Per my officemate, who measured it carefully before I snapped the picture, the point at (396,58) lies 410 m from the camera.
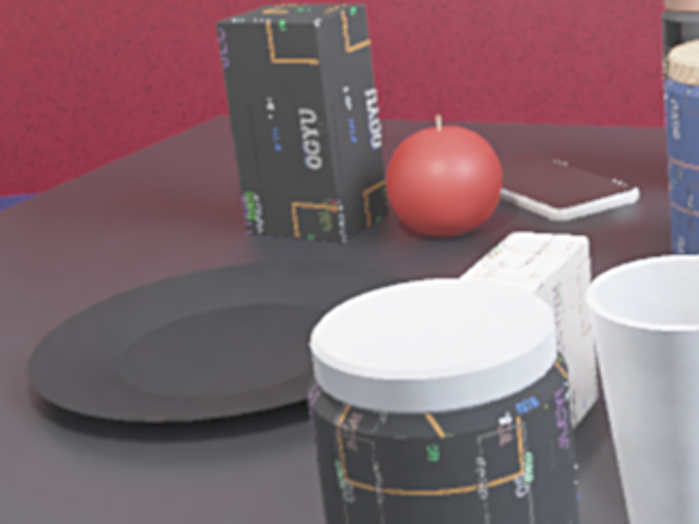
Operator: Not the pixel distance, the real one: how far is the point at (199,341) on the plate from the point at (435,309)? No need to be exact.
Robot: ~40cm
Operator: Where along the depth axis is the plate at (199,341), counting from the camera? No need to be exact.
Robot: ~85cm
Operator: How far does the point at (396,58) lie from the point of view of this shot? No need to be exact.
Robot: It looks closer to 406cm, so I'd double-check that 410 m.
